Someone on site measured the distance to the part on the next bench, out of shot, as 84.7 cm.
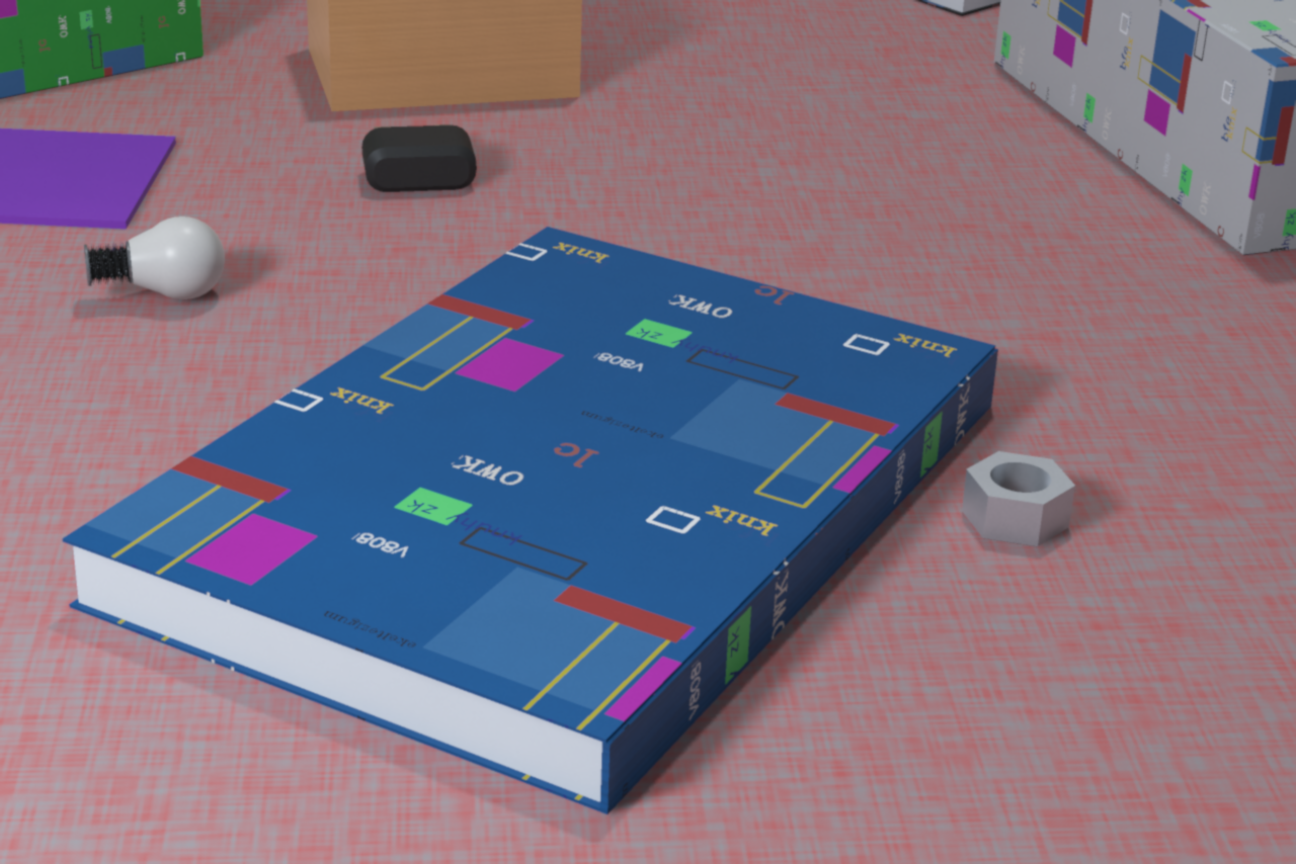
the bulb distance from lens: 71.8 cm
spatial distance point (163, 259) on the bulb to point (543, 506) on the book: 19.4 cm
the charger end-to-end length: 3.9 cm
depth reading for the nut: 61.5 cm
